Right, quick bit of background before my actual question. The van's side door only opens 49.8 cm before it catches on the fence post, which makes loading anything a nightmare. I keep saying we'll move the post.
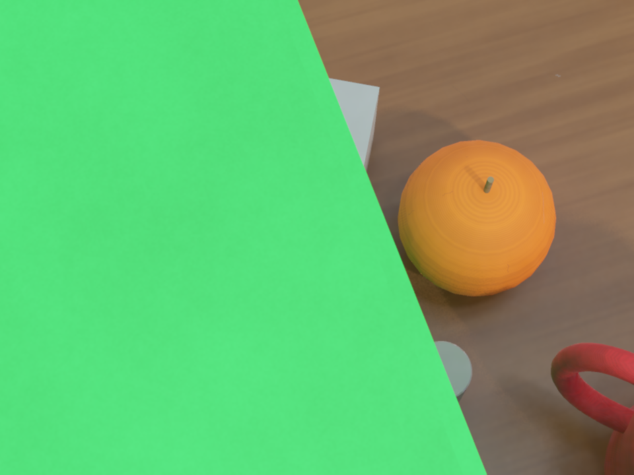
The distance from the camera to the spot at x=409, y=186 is 45 cm.
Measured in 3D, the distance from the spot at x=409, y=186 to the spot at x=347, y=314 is 23.9 cm.
